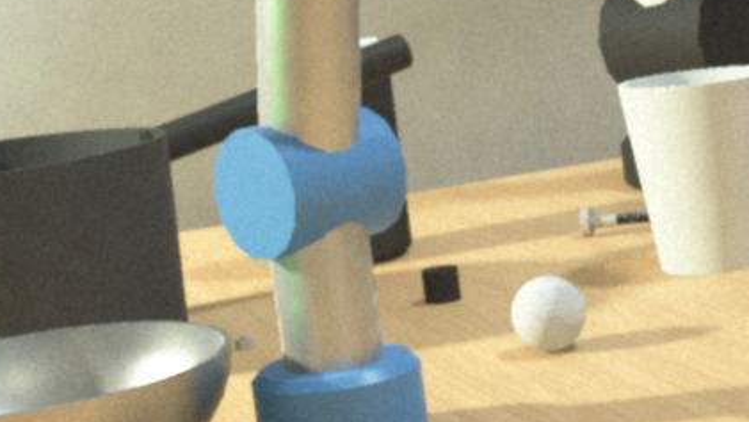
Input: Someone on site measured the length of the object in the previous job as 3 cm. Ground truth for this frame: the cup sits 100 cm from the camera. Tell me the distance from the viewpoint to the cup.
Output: 100 cm
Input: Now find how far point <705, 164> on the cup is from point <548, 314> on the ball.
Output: 16.7 cm
